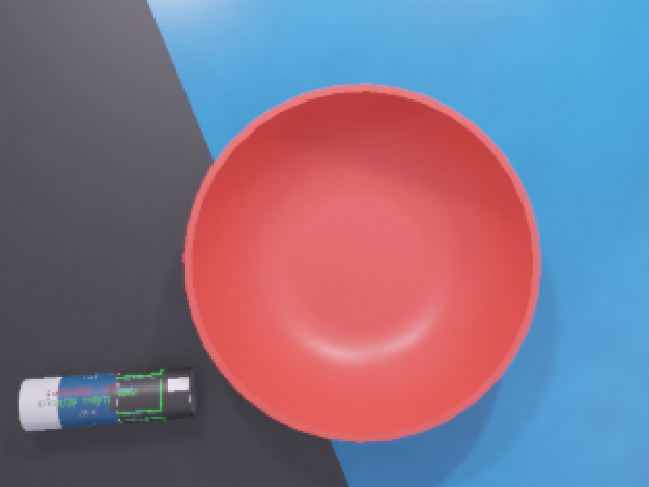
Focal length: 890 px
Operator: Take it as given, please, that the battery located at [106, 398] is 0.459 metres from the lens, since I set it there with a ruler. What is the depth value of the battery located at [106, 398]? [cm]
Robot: The answer is 45.9 cm.
